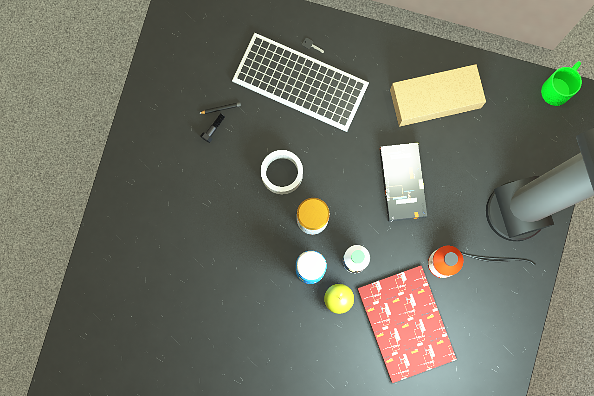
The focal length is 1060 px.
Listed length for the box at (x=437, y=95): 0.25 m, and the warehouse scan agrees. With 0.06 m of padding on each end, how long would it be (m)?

0.37

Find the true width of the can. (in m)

0.09

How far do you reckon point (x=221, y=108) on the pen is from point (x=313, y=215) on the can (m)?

0.43

